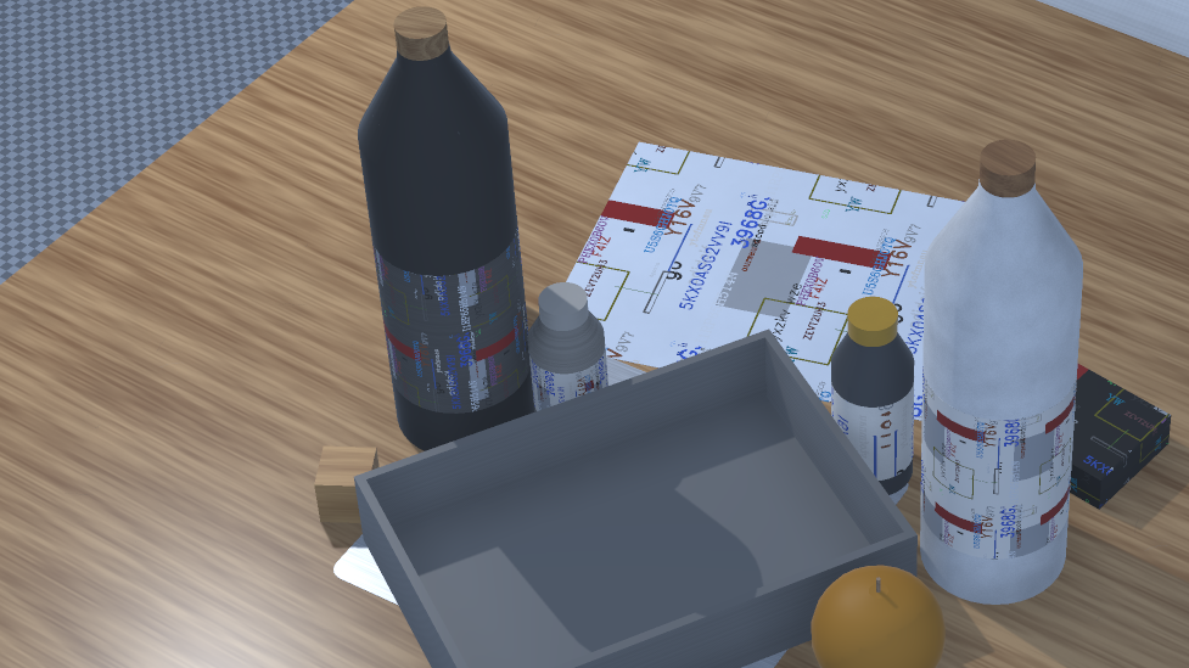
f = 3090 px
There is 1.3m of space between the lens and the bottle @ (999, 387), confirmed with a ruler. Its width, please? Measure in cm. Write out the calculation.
Depth = 130.0 cm (your figure)
Opposite edges: (922, 370), (1076, 373)
Apparent span = sqrt((1076 - 922)^2 + (373 - 370)^2) = 154 px
True span = depth * apparent span / focal length = 130.0 * 154 / 3090 = 6.5 cm
